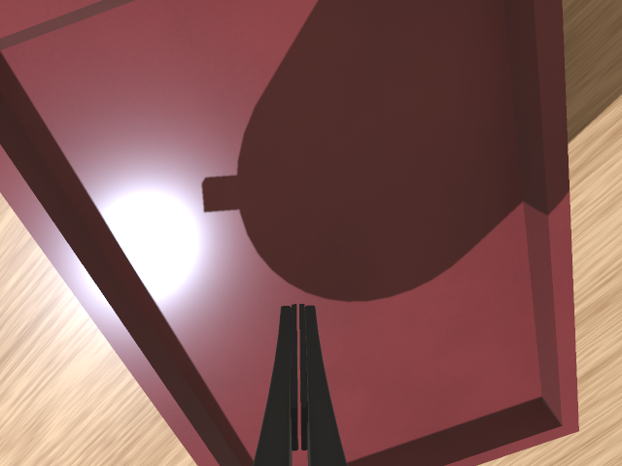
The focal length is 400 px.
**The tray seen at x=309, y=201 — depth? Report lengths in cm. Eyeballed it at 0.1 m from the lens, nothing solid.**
12.4 cm.

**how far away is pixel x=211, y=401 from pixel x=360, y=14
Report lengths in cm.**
13.9 cm.

